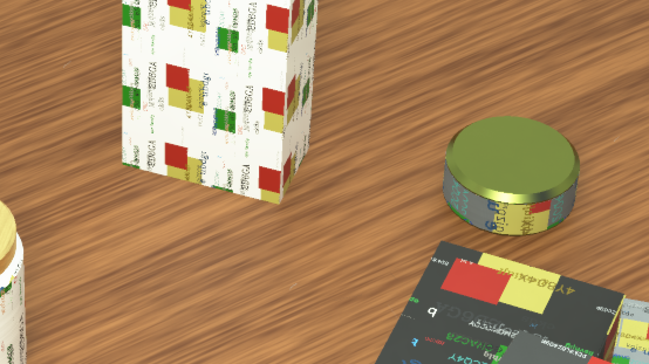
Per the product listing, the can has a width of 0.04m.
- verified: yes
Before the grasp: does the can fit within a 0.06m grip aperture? Yes.
